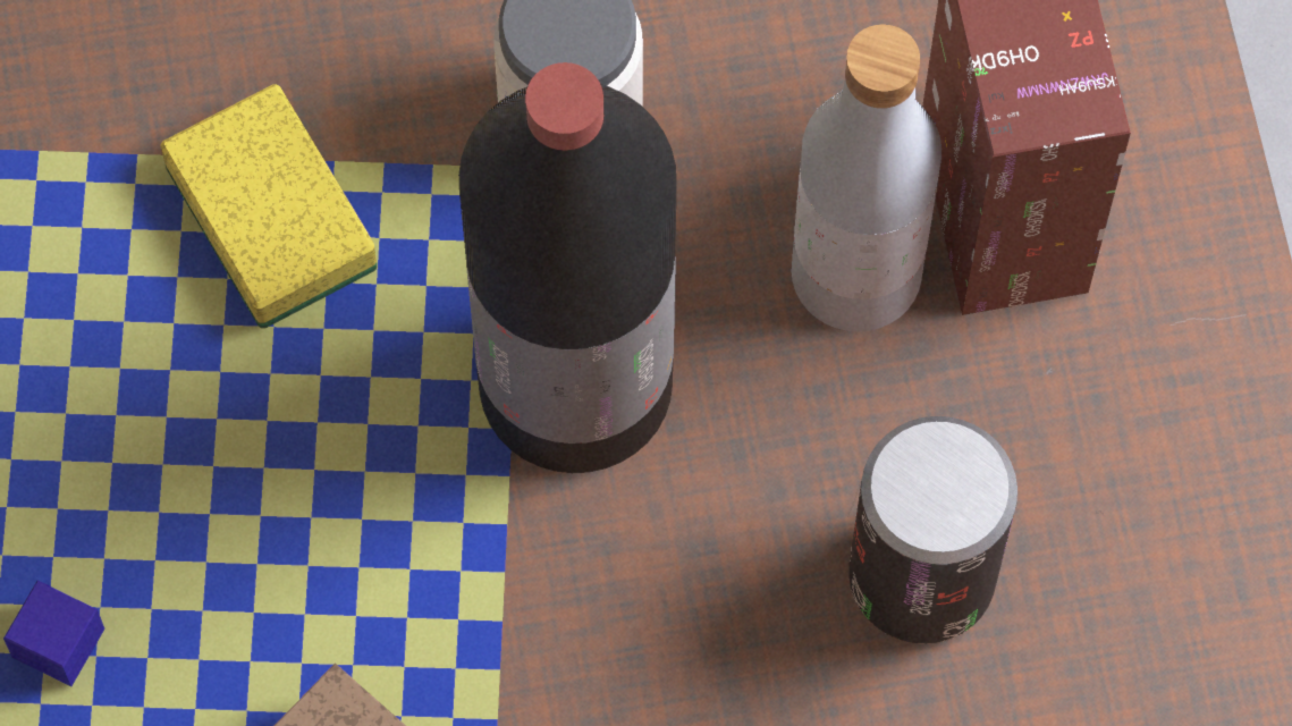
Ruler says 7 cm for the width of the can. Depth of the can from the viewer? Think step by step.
Physical size ≈ 7.0 cm (as stated)
Edges: (856, 515), (1005, 544)
Size in pixels = √((1005 − 856)² + (544 − 515)²) = 152 px
Focal length ≈ 4320 px
Depth = focal length × physical size ÷ size in pixels = 4320 × 7.0 ÷ 152 = 198.9 cm
